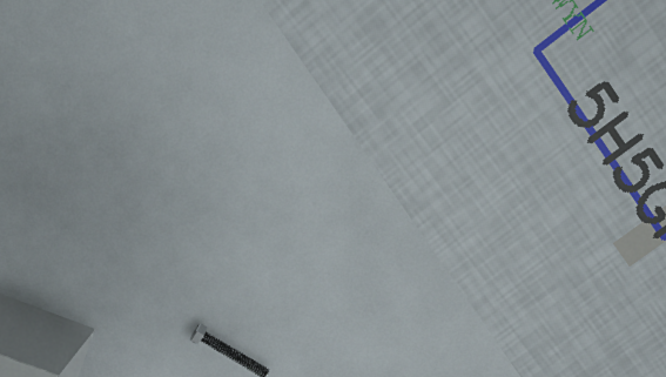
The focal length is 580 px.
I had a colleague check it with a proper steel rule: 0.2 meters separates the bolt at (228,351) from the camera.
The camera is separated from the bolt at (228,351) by 0.2 meters.
